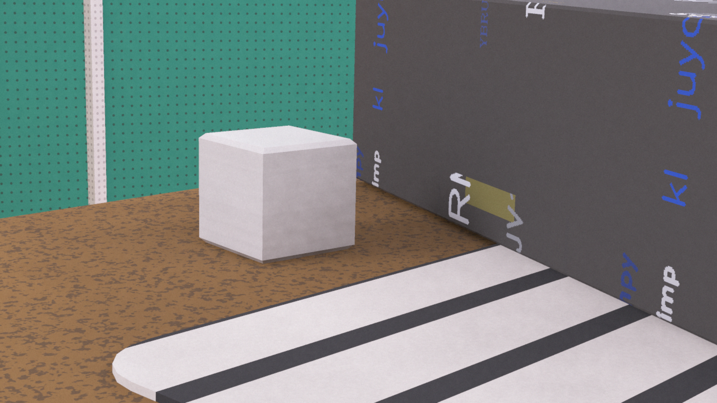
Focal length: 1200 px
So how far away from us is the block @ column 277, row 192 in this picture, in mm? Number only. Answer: 287
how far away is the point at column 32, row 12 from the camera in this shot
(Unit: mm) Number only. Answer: 2996
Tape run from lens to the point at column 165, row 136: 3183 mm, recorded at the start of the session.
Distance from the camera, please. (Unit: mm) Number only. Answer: 3183
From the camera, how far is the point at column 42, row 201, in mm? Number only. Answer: 3101
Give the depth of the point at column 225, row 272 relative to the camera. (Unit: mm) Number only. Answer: 281
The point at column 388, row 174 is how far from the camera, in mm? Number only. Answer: 365
